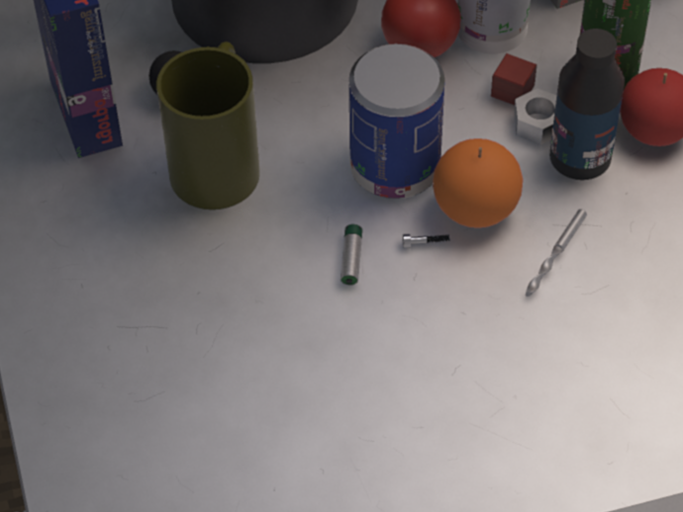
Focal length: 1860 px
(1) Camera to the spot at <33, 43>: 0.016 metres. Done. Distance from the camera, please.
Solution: About 1.6 metres, going by the photo. Is 0.016 metres a typo?
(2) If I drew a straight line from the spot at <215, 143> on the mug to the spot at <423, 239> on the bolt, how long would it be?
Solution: approximately 0.18 metres
